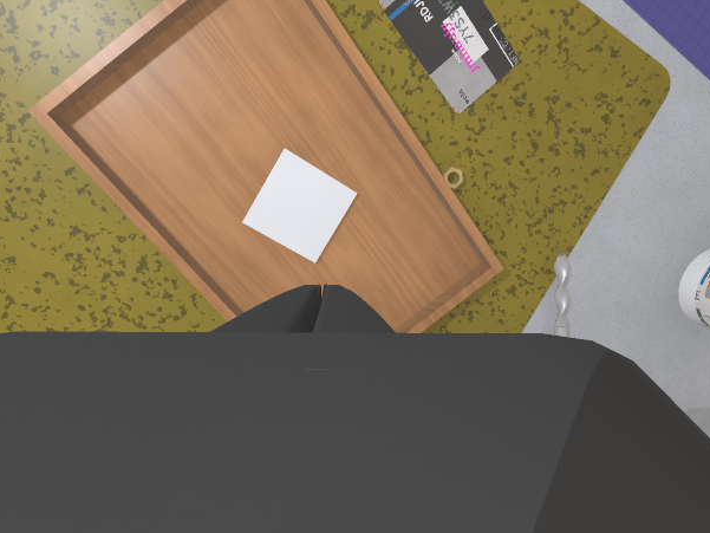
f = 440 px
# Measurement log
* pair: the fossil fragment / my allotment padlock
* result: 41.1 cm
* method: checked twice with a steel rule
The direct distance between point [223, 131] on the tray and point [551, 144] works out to 22.1 cm.
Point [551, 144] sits 30.6 cm from the camera.
